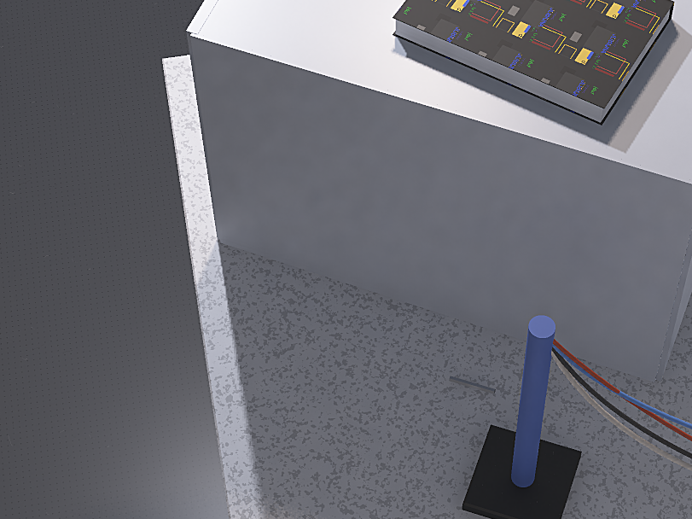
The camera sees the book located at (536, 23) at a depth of 154 centimeters.
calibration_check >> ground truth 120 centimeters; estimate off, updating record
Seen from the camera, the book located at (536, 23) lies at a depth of 120 centimeters.
